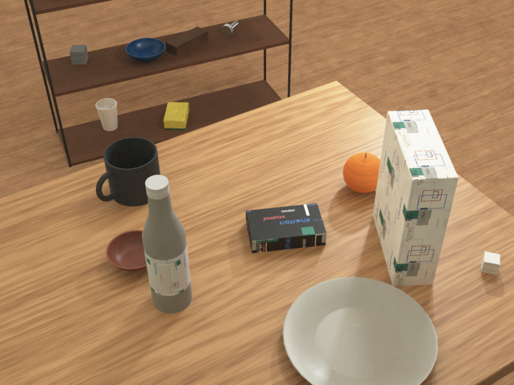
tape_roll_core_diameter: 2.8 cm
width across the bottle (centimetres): 6
